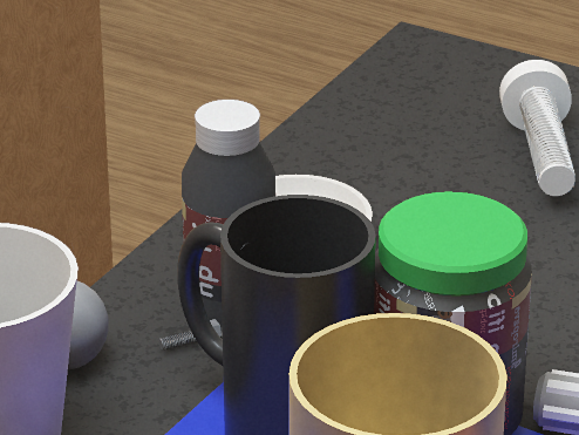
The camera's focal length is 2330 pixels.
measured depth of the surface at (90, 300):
42.3 inches
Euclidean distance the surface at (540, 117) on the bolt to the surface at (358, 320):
12.6 inches
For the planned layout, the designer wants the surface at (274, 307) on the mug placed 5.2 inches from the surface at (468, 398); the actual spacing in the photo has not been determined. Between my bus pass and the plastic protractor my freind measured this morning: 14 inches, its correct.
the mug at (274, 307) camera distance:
38.3 inches
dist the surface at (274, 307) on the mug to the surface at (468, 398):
3.5 inches
